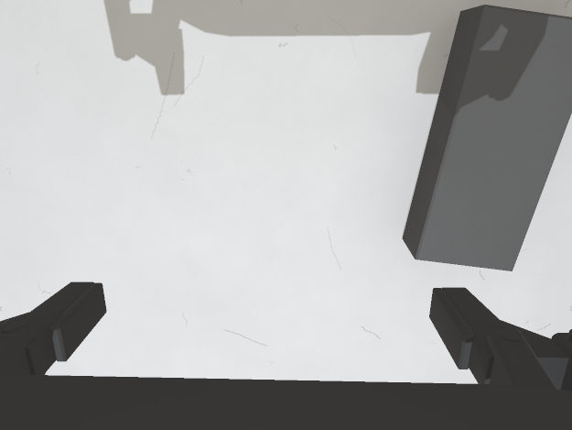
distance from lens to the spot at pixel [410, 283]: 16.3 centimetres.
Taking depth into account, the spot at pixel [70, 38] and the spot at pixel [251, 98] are 6.1 centimetres apart.
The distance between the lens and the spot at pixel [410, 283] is 16.3 centimetres.
